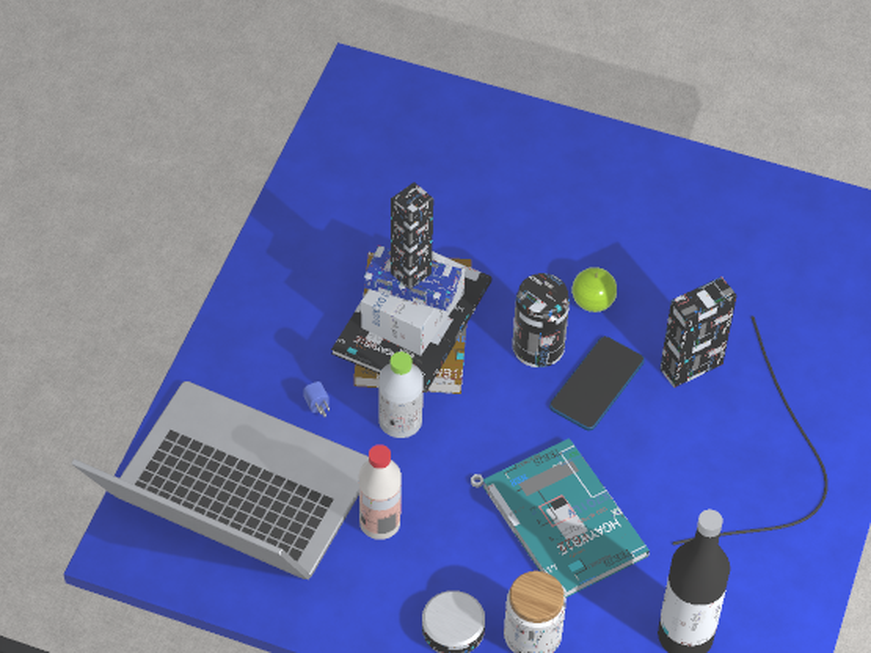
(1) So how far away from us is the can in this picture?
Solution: roughly 3.14 m
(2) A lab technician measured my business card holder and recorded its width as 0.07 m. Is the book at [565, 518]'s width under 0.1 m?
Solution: no
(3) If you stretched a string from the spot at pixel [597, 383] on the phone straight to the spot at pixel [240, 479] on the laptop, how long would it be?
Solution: roughly 0.54 m
